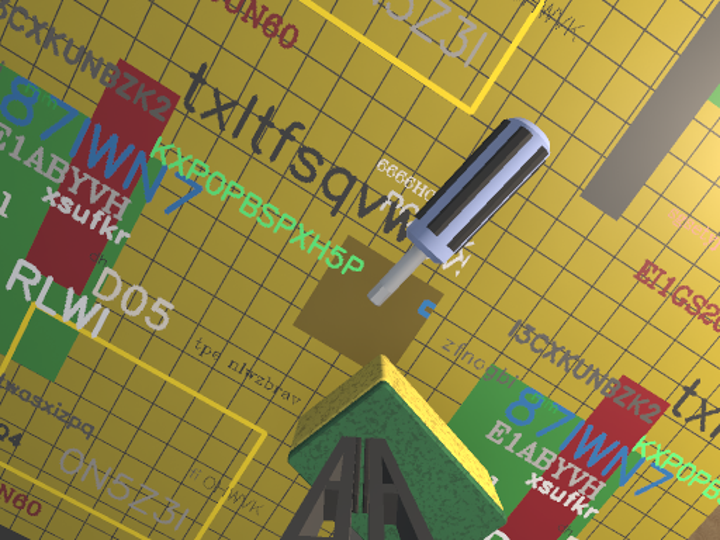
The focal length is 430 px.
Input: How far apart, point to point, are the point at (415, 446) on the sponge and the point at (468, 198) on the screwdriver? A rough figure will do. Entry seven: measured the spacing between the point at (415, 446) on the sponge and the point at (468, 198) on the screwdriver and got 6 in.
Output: 6 in
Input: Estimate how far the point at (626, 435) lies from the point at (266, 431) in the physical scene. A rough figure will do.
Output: 10 in
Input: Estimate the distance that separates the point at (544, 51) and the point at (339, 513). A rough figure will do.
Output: 11 in
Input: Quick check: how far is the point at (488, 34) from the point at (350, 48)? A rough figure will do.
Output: 3 in
